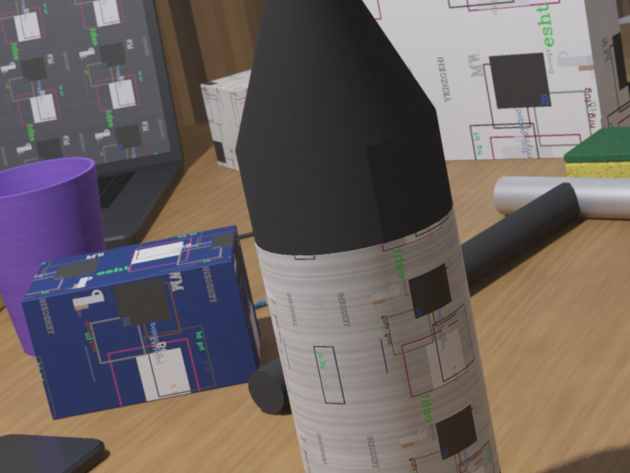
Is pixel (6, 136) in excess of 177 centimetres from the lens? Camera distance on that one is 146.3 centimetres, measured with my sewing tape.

no

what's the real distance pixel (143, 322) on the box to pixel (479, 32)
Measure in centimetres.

47.5 centimetres

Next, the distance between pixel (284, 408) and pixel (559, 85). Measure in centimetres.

47.3 centimetres

